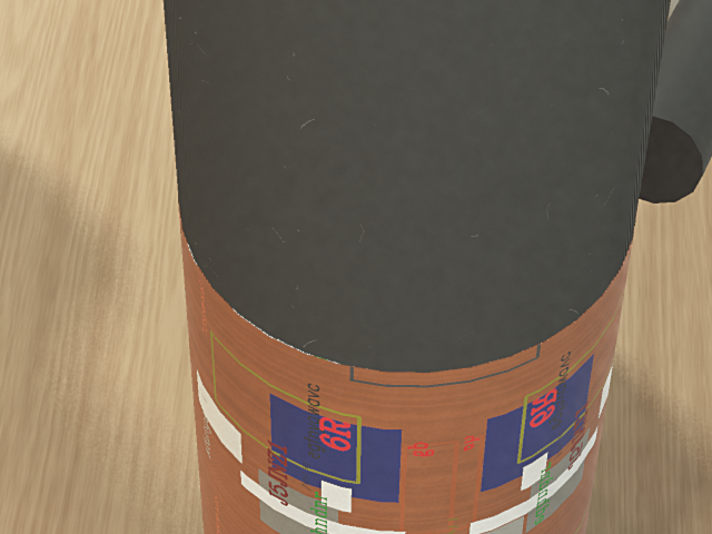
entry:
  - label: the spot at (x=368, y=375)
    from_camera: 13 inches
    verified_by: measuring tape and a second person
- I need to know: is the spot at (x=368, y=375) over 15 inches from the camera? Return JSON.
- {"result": false}
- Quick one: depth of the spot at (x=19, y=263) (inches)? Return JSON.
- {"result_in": 19.8}
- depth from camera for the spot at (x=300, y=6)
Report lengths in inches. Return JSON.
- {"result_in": 11.1}
